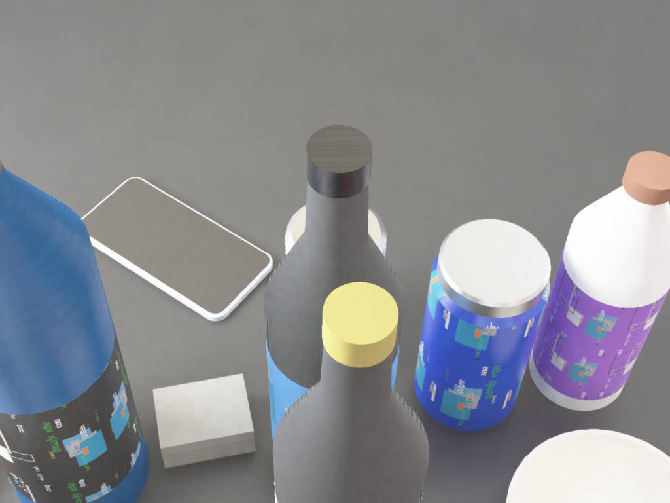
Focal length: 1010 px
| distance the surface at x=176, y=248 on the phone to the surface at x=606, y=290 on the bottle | 34.1 centimeters. |
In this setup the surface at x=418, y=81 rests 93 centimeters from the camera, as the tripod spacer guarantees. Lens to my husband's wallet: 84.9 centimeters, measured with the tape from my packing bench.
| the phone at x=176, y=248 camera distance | 79.2 centimeters. |
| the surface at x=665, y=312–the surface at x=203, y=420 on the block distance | 36.1 centimeters. |
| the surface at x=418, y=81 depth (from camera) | 93 centimeters. |
